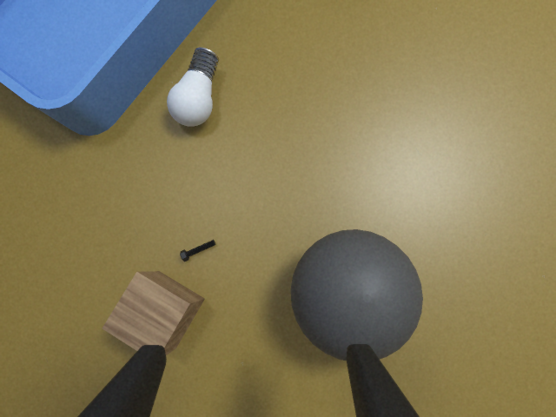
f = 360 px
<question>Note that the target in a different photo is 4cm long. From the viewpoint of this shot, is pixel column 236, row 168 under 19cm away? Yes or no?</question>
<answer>no</answer>
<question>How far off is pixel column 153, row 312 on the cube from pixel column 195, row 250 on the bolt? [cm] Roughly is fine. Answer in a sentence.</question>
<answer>Pixel column 195, row 250 on the bolt and pixel column 153, row 312 on the cube are 5cm apart.</answer>
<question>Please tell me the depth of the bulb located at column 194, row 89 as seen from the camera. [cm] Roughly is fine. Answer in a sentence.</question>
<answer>The z-distance from the camera to the bulb located at column 194, row 89 is 22cm.</answer>
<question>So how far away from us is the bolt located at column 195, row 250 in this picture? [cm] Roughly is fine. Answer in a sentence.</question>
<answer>Along the camera's viewing axis, the bolt located at column 195, row 250 is 23cm out.</answer>
